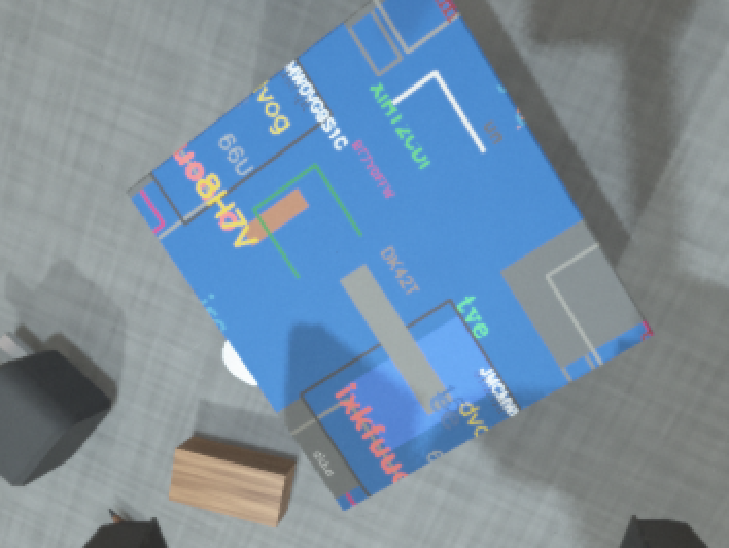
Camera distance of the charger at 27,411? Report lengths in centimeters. 24.9 cm
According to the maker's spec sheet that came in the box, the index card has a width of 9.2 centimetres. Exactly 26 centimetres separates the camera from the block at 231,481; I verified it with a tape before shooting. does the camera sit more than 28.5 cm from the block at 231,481 No
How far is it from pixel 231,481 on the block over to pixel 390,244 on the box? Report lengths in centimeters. 14.2 cm
